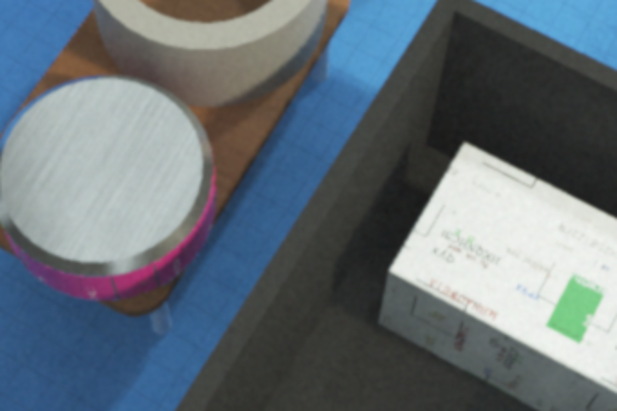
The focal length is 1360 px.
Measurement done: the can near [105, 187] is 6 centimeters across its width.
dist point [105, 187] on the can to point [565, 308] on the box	13.2 centimeters
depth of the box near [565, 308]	38.2 centimeters
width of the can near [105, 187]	6 centimeters
